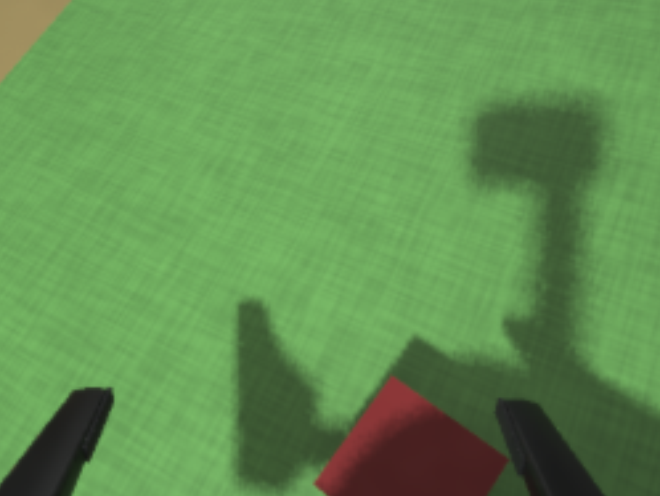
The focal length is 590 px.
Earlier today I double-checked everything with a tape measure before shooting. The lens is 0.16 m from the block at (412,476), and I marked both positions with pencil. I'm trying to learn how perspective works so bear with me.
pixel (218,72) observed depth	0.287 m
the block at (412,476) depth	0.16 m
